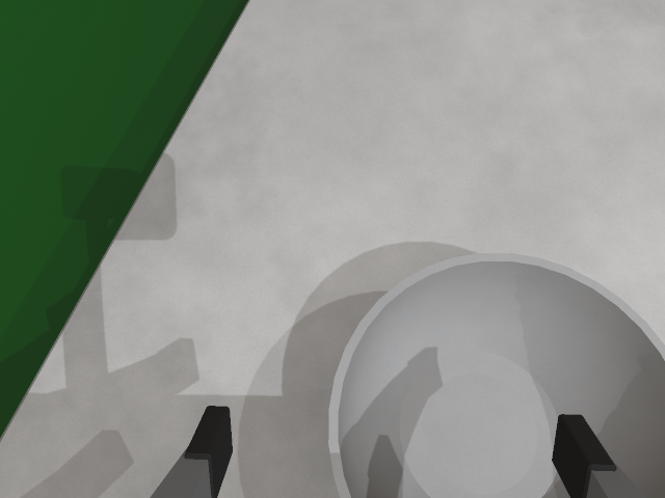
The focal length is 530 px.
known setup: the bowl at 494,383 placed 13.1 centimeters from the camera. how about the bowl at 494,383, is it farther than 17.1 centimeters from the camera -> no
